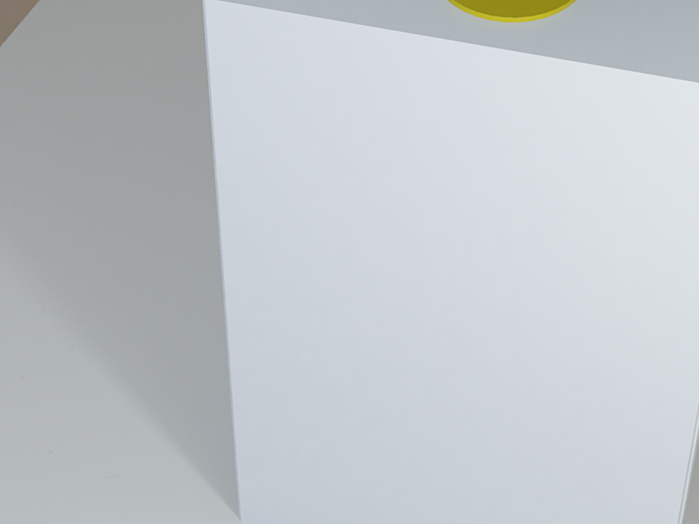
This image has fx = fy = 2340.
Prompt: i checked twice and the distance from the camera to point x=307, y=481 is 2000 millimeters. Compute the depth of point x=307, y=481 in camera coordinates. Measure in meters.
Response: 2

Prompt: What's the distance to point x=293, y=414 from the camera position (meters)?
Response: 1.93

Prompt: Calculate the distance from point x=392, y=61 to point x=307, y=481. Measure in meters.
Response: 0.52

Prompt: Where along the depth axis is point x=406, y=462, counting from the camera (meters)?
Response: 1.94

